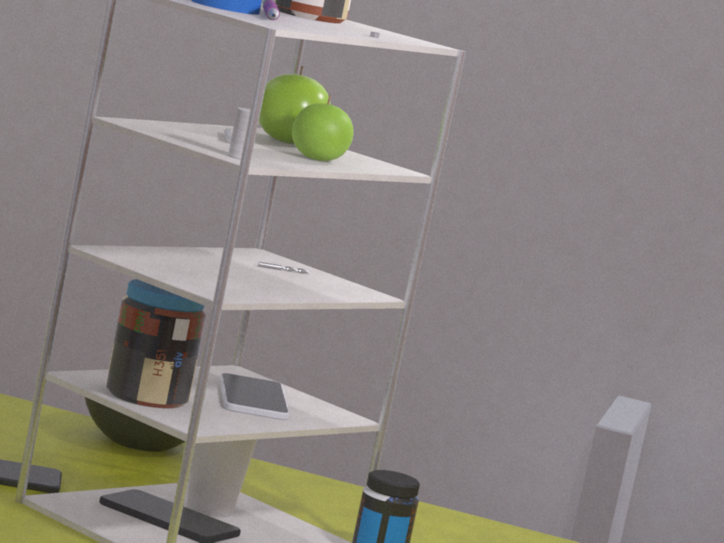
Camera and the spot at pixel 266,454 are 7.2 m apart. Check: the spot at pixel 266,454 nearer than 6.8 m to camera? No.
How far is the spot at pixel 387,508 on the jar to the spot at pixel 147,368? About 0.4 m.
